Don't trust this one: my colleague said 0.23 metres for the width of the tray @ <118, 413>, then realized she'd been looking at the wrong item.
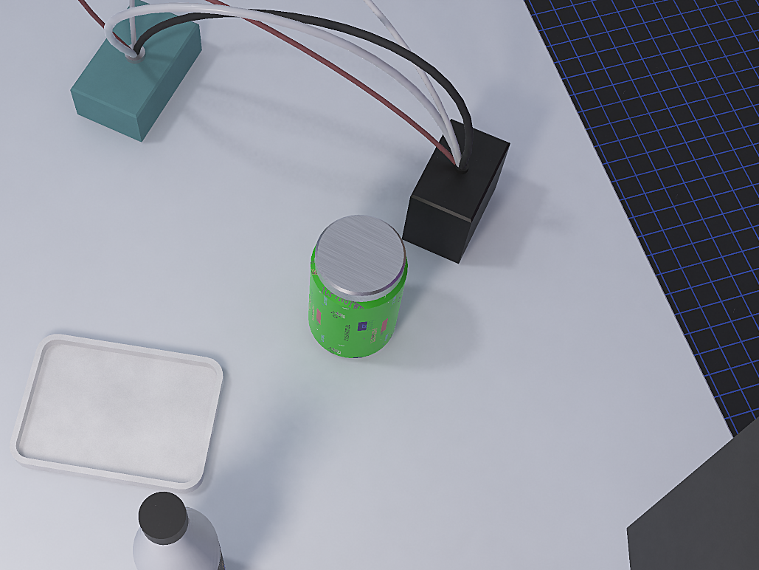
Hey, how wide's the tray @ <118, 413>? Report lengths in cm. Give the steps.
Distance from the camera ≈ 94.7 cm
Edges: (22, 397), (213, 428)
Apparent size = √((213 − 22)² + (428 − 397)²) = 193 px
Focal length ≈ 1110 px
True size = distance from the camera × apparent size ÷ focal length = 94.7 × 193 ÷ 1110 = 16.5 cm
